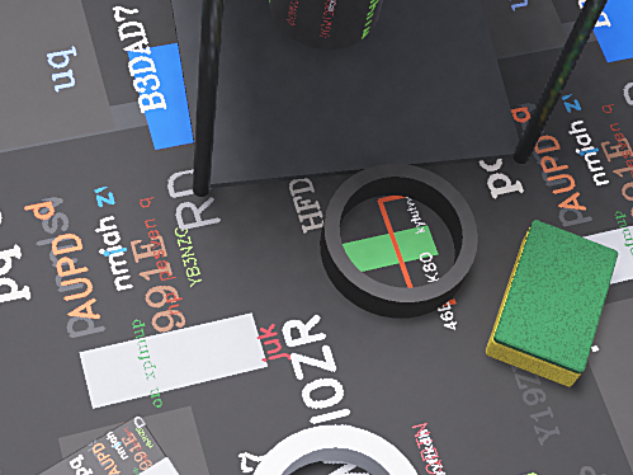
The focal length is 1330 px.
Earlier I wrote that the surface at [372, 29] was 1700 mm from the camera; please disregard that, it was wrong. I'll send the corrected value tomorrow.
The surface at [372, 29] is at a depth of 886 mm.
